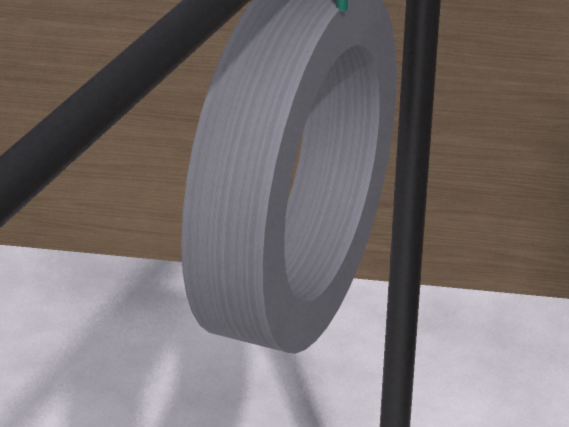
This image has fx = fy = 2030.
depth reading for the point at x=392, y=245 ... 67 cm.
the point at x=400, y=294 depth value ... 68 cm.
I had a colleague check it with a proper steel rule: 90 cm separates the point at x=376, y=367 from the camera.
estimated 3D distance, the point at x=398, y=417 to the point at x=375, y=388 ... 18 cm.
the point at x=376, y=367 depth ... 90 cm.
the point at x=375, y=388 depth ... 89 cm.
